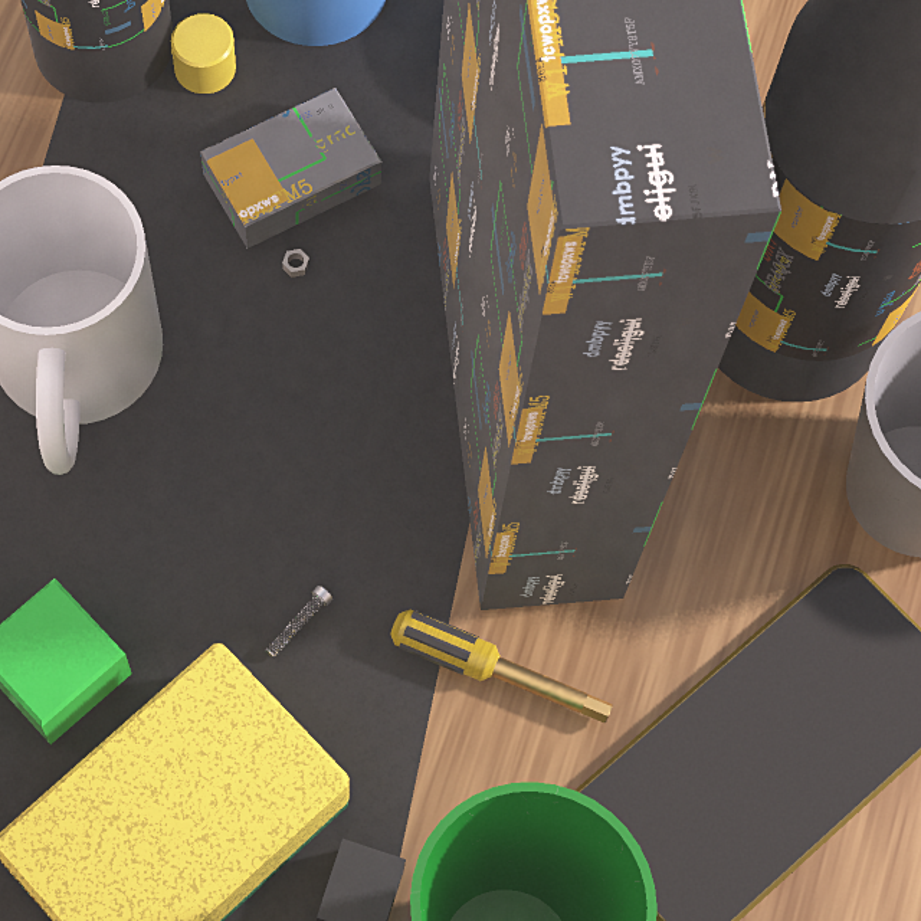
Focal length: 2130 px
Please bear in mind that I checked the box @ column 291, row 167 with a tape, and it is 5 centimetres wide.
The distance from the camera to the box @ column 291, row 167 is 99 centimetres.
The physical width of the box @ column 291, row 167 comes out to 5 centimetres.
